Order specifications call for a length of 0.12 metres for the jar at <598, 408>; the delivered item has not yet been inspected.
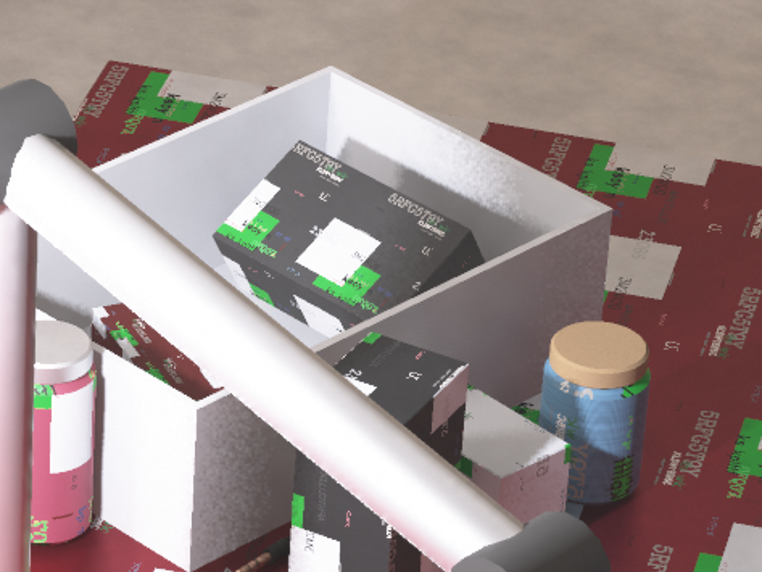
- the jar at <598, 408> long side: 0.11 metres
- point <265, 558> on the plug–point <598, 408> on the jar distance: 0.23 metres
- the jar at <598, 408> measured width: 0.07 metres
